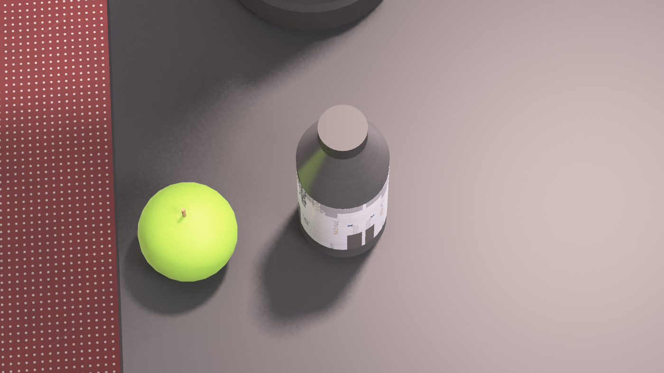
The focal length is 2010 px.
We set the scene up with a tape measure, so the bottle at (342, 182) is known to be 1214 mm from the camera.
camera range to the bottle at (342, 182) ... 1214 mm
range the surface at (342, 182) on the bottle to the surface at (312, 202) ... 38 mm
